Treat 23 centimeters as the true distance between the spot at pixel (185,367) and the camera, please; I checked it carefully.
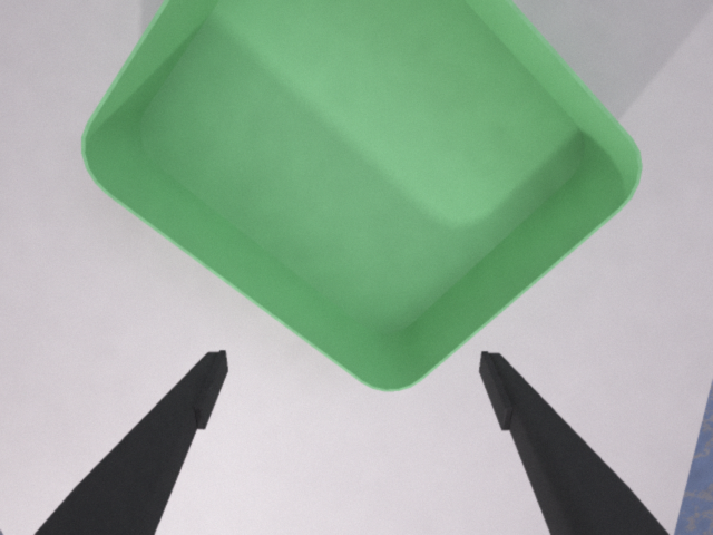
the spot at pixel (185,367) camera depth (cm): 23
